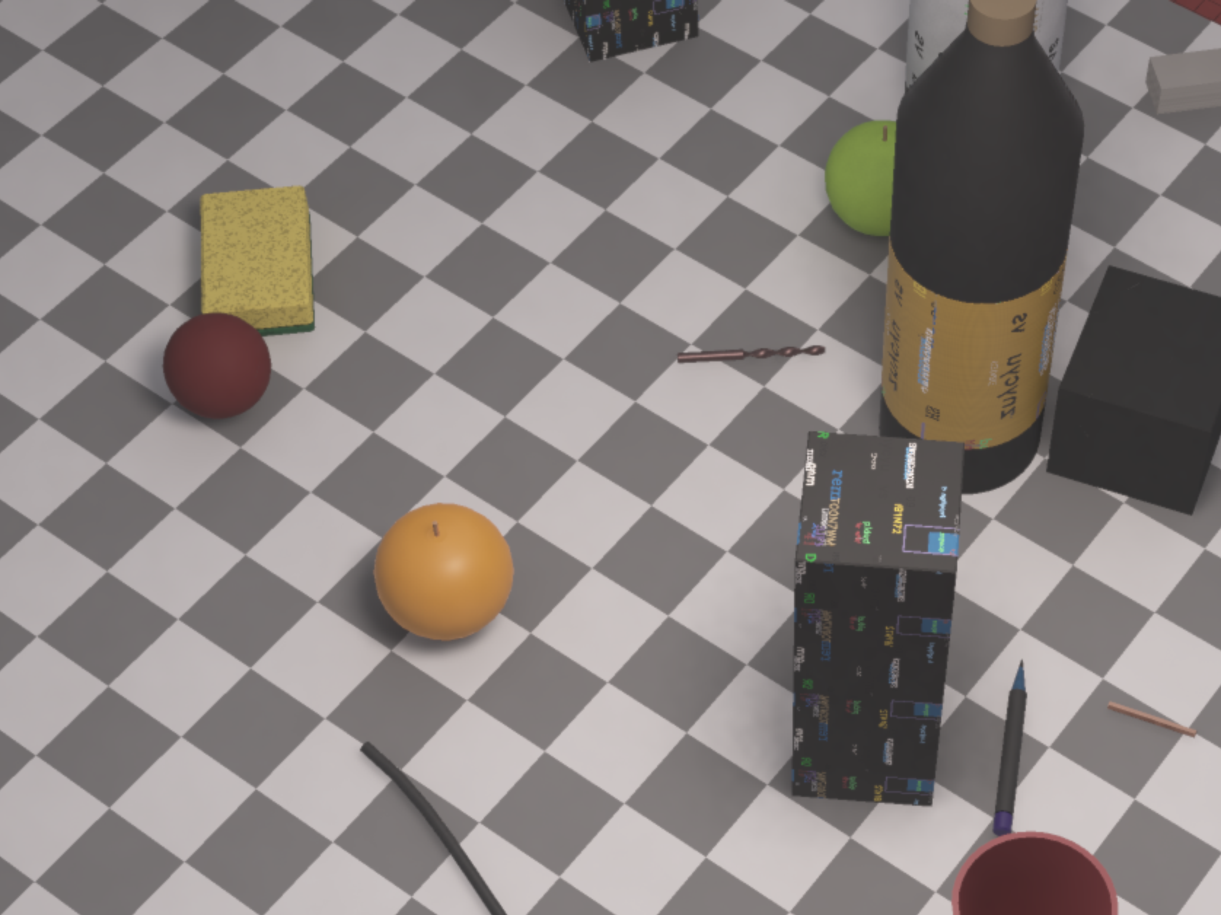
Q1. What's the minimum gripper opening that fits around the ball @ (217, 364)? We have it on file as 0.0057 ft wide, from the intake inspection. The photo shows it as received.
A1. About 0.2 ft, going by the photo. Is 0.0057 ft a typo?

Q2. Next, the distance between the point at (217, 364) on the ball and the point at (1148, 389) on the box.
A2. 1.6 ft

